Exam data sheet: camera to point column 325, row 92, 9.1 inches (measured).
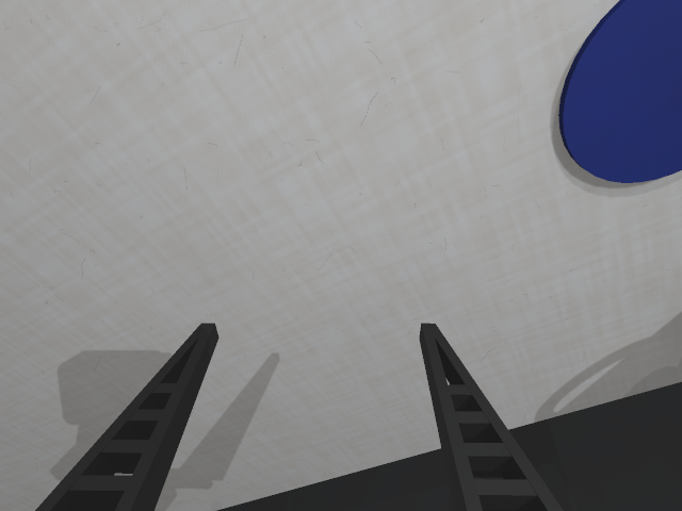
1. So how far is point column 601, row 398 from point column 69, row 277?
roughly 20.8 inches
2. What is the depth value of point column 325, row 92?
9.1 inches
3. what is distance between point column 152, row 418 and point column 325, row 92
roughly 7.7 inches
